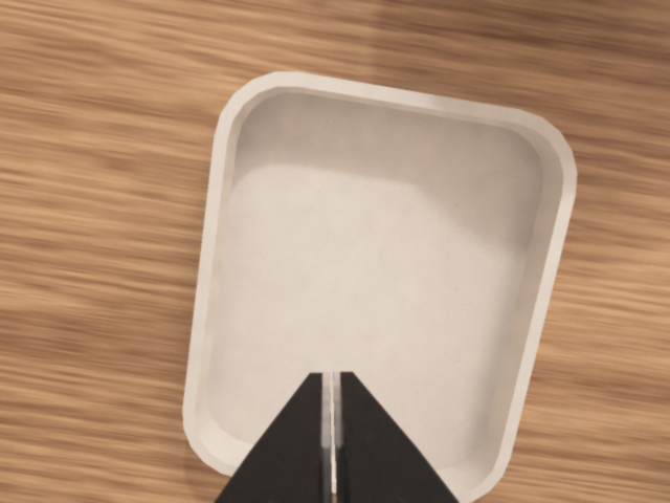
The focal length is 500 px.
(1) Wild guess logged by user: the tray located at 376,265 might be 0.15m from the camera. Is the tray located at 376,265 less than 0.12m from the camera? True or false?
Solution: false
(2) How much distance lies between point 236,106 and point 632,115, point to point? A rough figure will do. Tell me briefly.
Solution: Estimated: 0.13m.
